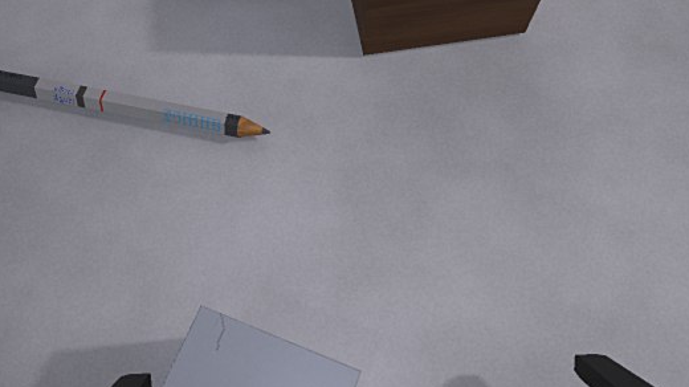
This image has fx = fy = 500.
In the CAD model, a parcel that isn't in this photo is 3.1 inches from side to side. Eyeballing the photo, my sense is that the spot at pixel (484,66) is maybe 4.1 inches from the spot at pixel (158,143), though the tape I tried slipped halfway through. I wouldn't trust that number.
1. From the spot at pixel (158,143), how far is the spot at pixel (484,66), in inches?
4 inches
